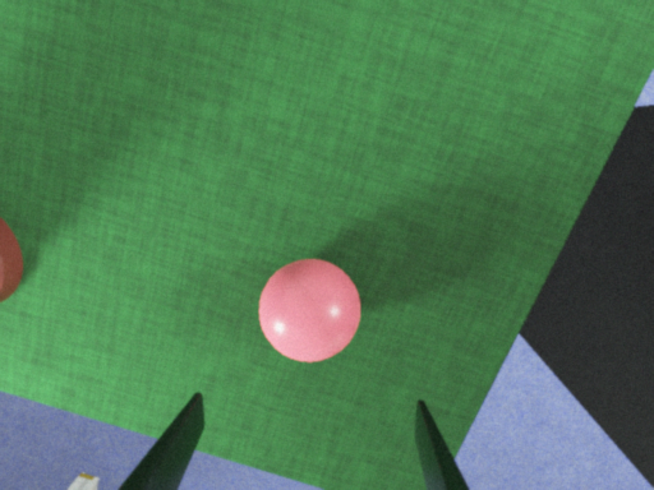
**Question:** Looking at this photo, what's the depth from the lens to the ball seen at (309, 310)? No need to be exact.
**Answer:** 22 cm

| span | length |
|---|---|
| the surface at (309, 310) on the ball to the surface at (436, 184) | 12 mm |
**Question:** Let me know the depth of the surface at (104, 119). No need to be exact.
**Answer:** 27 cm

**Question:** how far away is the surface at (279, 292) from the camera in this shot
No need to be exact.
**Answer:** 23 cm

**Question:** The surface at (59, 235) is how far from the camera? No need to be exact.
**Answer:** 29 cm

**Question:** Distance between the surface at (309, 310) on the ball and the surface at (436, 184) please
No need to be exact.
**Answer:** Roughly 12 cm. The 12 mm figure must have the wrong number or unit.

